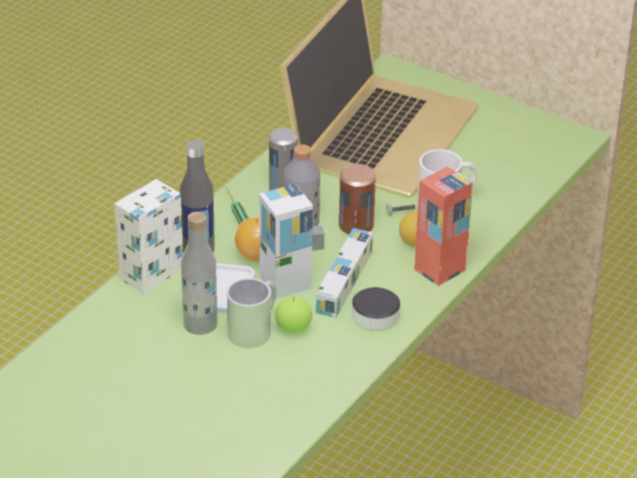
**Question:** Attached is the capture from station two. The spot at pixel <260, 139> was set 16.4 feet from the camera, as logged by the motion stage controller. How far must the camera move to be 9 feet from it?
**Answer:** 7.4 feet

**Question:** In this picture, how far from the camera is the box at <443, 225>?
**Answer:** about 10.5 feet

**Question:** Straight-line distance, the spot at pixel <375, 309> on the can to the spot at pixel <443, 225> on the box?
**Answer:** about 0.6 feet

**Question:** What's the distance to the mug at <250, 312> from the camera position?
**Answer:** about 10.2 feet

